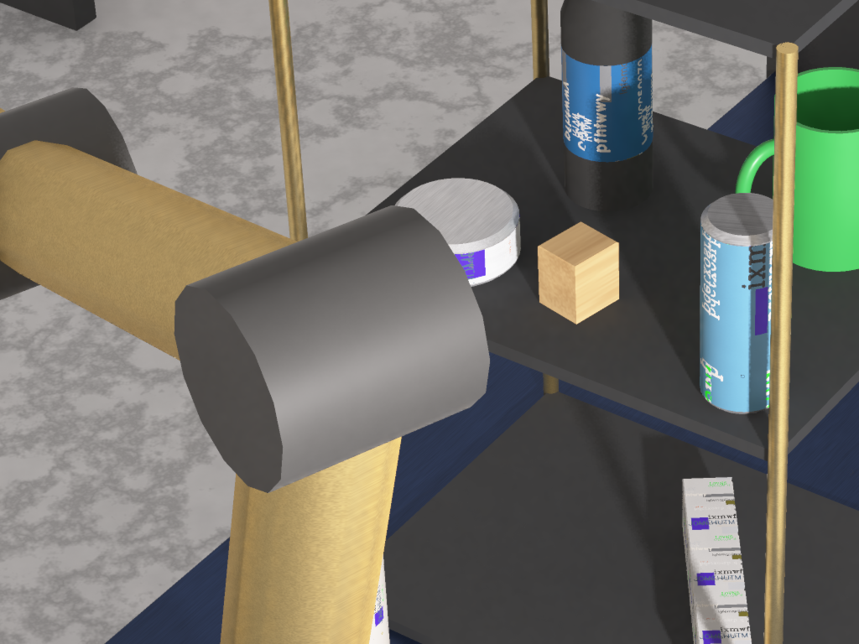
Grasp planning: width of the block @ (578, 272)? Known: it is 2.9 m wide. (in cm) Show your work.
2.9 m can't be right, so I'll go by the picture.
Distance from the camera ≈ 202.2 cm
Endpoints: (539, 274), (619, 271)
Apparent span = √((619 - 539)² + (274 - 271)²) = 80 px
Focal length ≈ 3150 px
Real span = distance from the camera · apparent span / focal length = 202.2 · 80 / 3150 = 5.1 cm
